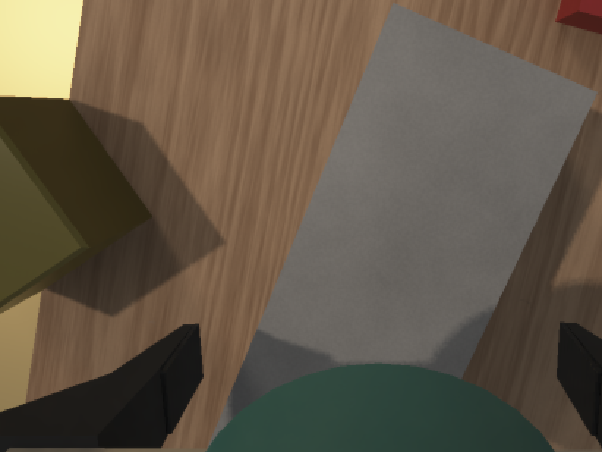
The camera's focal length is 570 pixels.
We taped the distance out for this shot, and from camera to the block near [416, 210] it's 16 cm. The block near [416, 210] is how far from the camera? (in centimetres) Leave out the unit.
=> 16
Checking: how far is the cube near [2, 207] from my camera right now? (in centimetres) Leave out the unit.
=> 17.8
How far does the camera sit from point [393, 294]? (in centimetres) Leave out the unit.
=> 16.6
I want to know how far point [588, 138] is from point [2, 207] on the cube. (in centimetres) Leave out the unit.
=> 20.2
